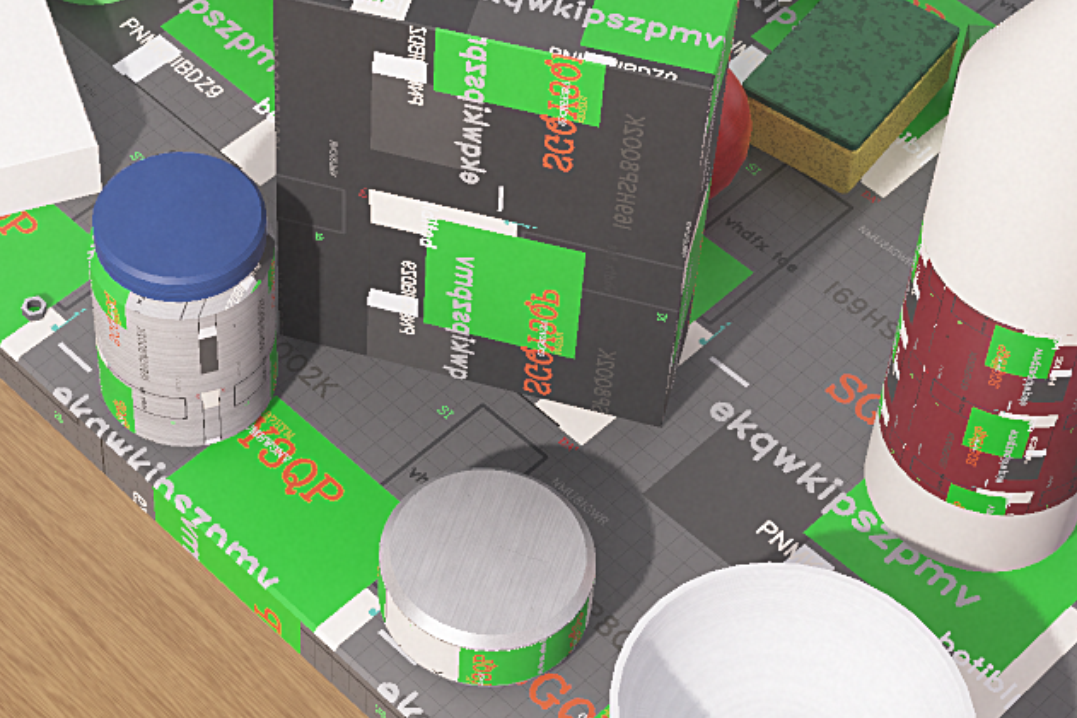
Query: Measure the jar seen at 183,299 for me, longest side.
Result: About 12.5 cm.
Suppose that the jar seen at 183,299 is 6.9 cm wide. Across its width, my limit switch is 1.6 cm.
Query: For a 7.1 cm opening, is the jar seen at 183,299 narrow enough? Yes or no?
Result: Yes.
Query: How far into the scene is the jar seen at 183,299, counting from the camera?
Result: About 105.3 cm.
